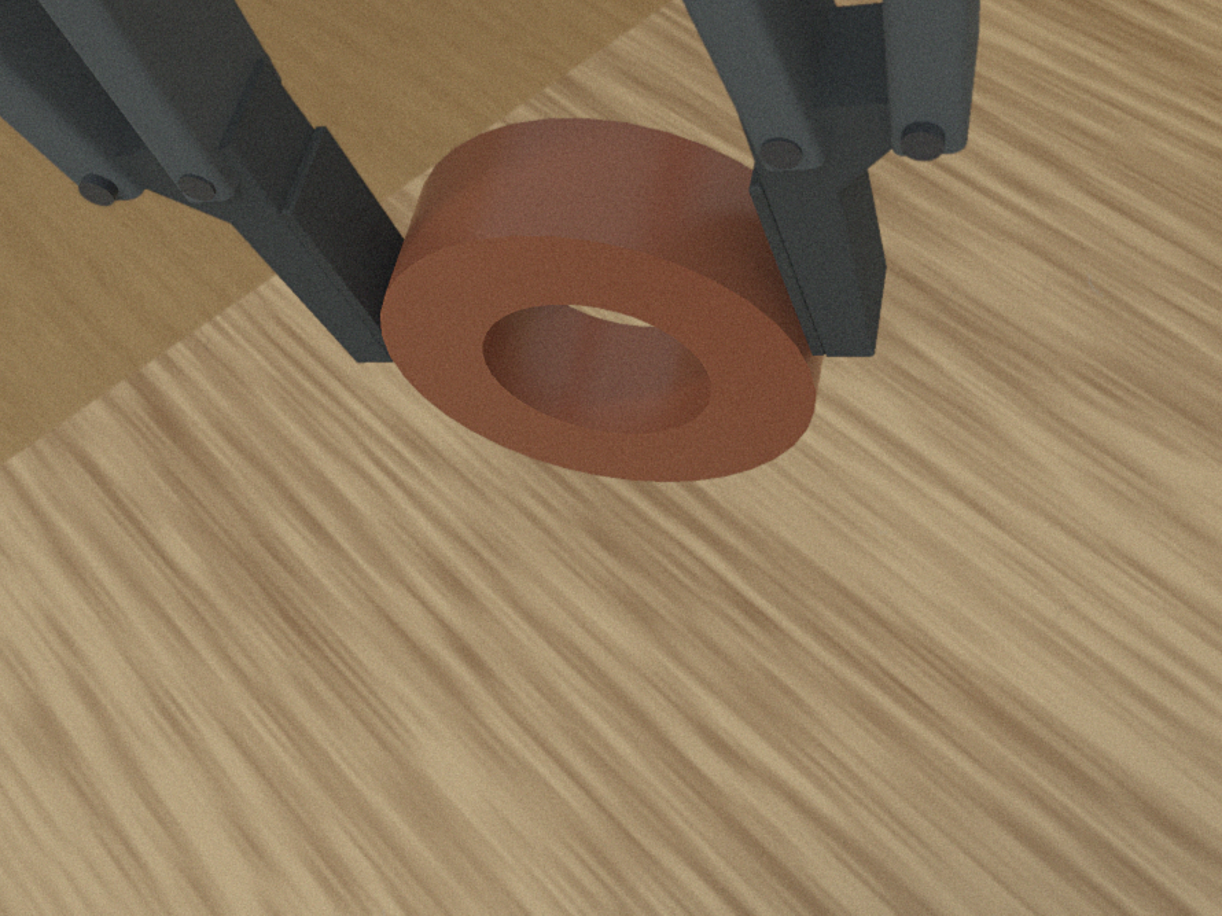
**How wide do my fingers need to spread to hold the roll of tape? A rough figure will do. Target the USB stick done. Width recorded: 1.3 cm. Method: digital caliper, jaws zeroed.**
Around 5 cm across.

